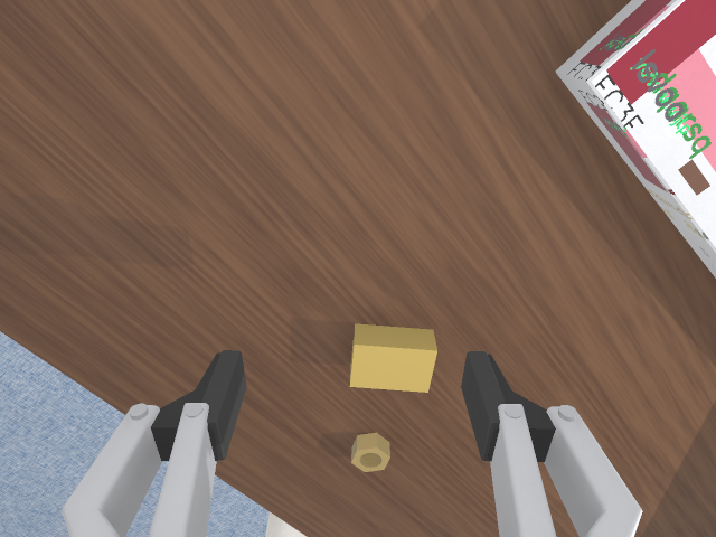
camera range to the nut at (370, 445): 0.24 m.
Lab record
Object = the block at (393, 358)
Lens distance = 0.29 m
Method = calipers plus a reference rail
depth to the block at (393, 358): 0.29 m.
